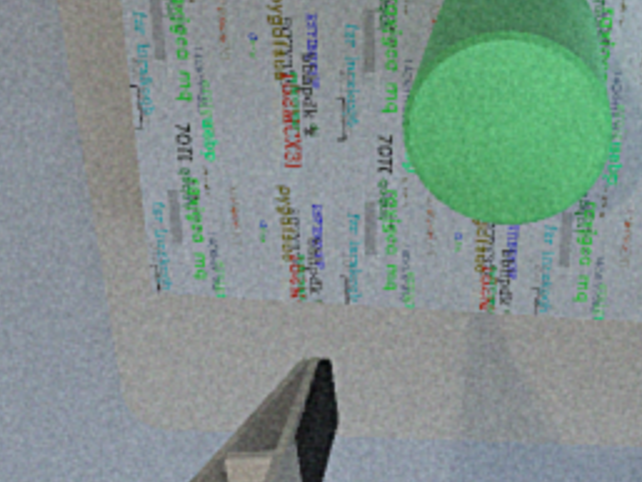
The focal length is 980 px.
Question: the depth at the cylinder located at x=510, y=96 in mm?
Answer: 177

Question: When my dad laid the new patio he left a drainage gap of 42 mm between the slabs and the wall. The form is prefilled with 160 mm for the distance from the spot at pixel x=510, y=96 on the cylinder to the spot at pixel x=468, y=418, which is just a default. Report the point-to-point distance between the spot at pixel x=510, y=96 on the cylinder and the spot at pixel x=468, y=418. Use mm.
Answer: 169

